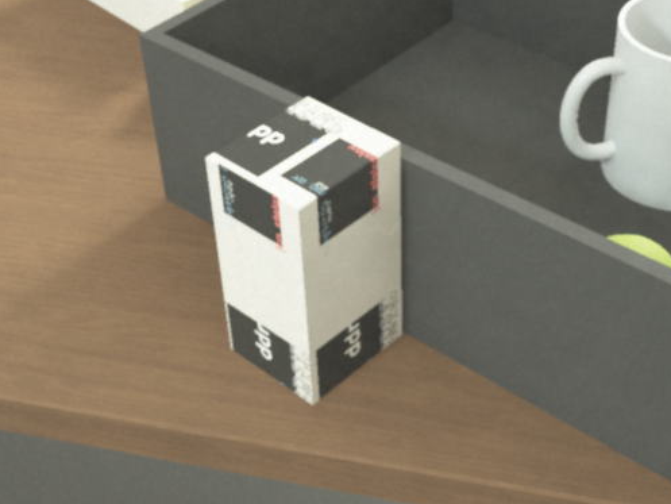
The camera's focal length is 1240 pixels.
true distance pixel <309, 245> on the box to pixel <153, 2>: 407 mm.
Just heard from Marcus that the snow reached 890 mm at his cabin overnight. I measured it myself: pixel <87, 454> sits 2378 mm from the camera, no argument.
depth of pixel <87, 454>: 2378 mm.
